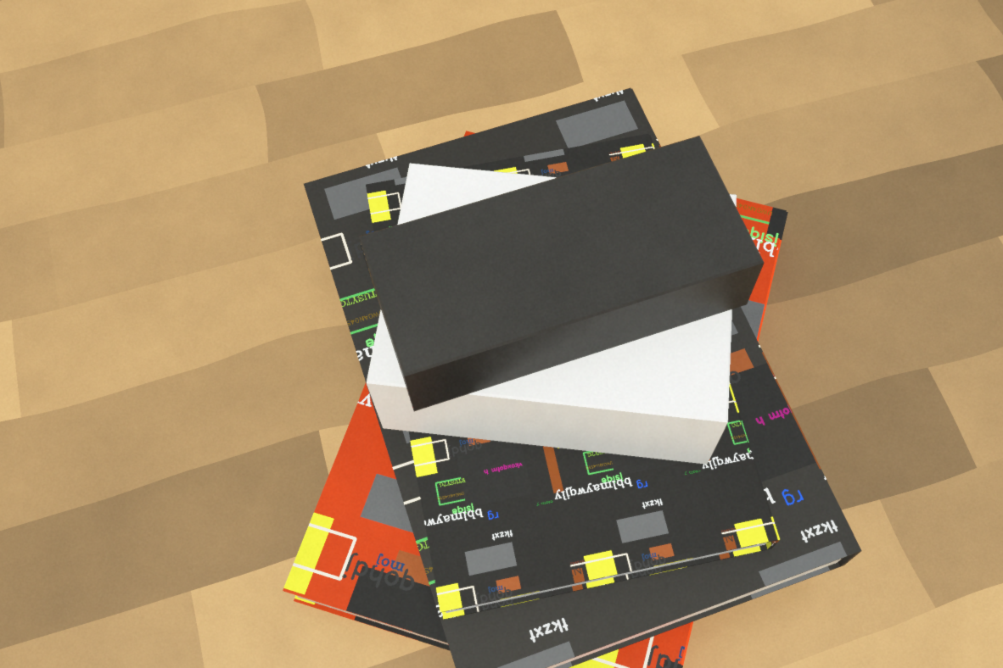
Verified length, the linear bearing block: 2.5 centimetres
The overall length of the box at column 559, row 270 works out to 12.9 centimetres.
